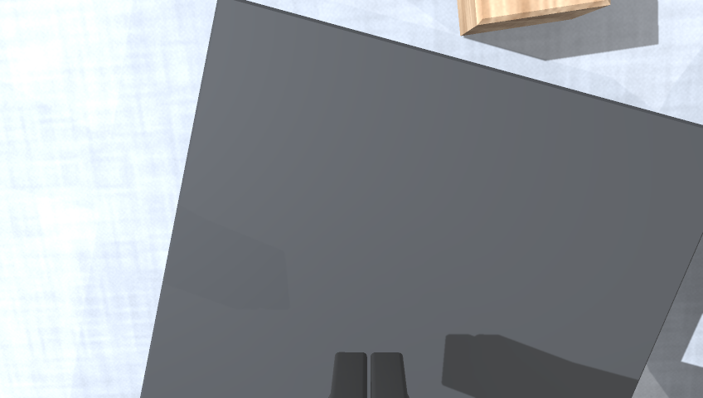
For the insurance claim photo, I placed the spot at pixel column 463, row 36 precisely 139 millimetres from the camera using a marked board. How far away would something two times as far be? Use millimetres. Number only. 278
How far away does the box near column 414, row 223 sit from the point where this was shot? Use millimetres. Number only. 124
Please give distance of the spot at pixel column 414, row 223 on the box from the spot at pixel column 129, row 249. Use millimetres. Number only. 92
